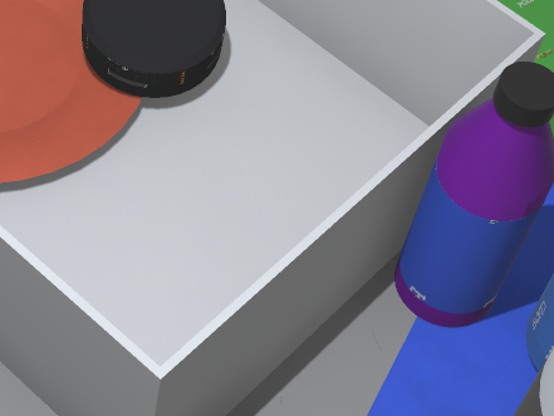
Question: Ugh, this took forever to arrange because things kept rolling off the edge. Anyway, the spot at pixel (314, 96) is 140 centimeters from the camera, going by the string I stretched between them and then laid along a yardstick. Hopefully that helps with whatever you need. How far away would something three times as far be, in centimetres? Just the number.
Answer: 420

